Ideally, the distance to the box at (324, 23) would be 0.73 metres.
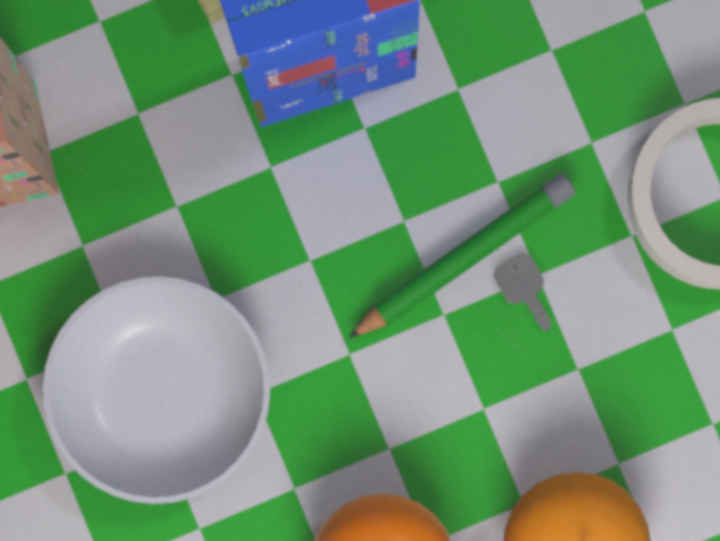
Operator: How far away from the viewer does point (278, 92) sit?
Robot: ~1.12 metres.
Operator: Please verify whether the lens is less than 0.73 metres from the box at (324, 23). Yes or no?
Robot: No.
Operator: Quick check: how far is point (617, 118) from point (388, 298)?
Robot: ~0.15 metres.
